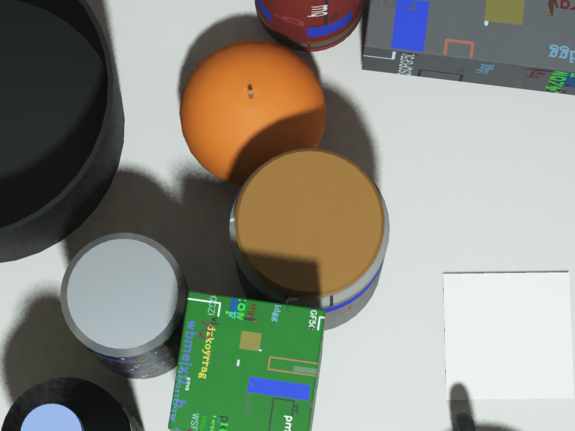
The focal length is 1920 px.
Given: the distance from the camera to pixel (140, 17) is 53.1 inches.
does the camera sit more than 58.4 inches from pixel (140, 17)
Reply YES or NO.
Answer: NO.
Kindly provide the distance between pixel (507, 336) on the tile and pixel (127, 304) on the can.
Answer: ~11.1 inches.
